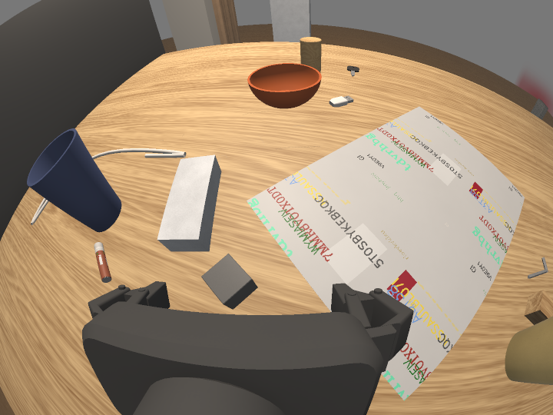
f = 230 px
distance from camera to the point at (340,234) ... 0.178 m
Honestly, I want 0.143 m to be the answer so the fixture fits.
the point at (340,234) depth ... 0.178 m
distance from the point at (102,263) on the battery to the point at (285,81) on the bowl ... 0.325 m
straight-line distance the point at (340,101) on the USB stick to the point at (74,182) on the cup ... 0.314 m
